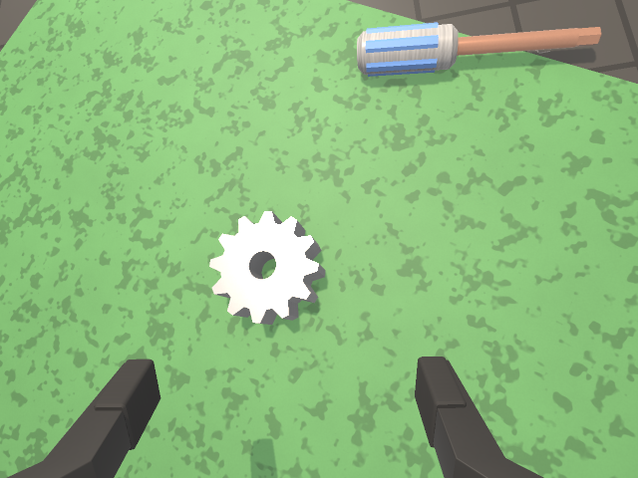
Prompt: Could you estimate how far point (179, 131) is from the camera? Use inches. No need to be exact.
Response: 9 inches

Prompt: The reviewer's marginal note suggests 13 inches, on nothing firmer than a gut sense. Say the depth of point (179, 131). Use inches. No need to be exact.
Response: 9 inches

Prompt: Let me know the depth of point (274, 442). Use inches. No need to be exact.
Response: 7 inches

